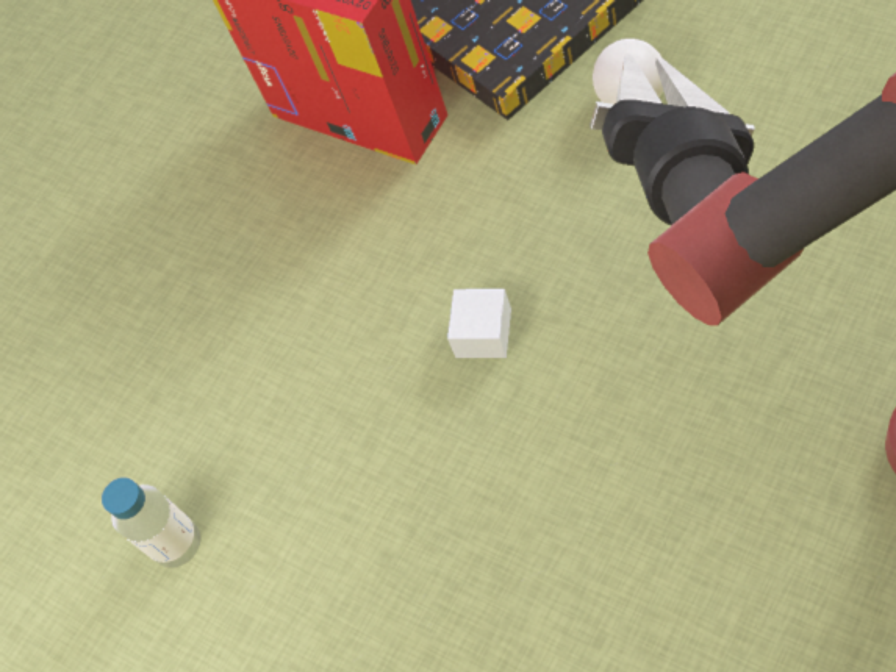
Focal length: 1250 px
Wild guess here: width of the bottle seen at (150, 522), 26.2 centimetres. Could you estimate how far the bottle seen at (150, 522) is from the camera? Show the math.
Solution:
Physical size ≈ 4.4 cm
Edges: (131, 543), (168, 499)
Size in pixels = sqrt((168 - 131)^2 + (543 - 499)^2) = 57 px
Depth = focal length * physical size / size in pixels = 1250 * 4.4 / 57 = 96.5 cm
